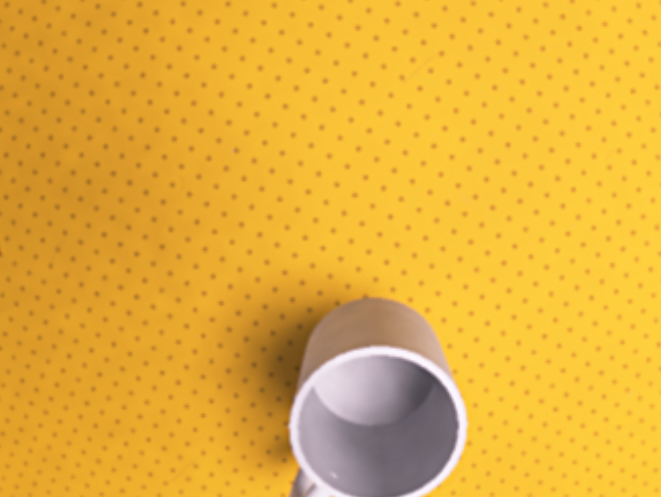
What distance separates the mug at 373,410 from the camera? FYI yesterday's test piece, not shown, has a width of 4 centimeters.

around 34.8 centimeters

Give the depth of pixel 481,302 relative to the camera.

around 34 centimeters

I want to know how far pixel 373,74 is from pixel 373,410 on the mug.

around 17.7 centimeters

